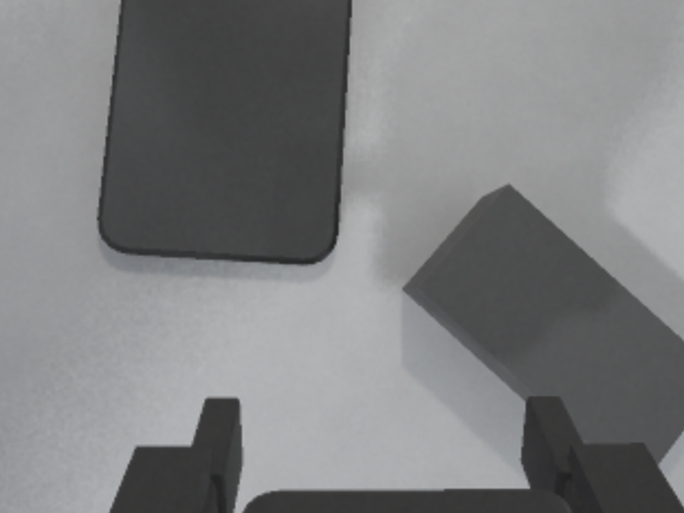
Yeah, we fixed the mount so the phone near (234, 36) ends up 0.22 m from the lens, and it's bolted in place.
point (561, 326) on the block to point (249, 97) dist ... 0.114 m
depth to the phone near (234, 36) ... 0.22 m
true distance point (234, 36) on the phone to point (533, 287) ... 0.118 m
